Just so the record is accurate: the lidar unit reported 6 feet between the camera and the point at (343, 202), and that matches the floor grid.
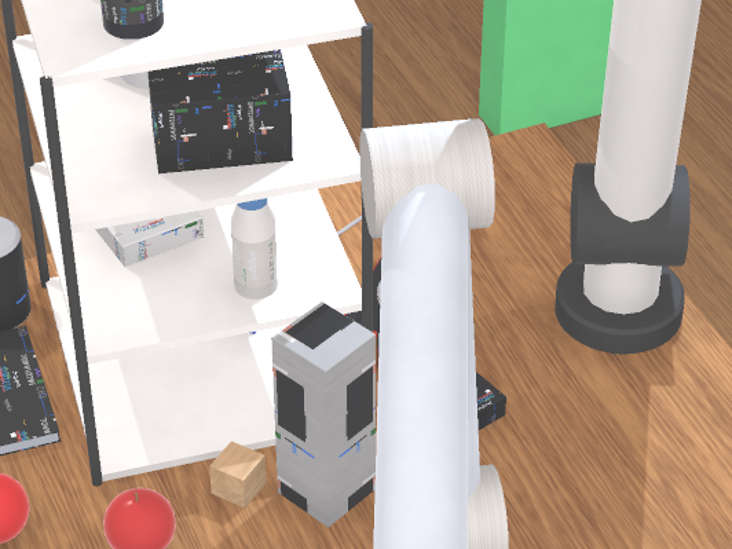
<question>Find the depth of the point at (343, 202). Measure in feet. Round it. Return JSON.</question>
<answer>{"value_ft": 6}</answer>
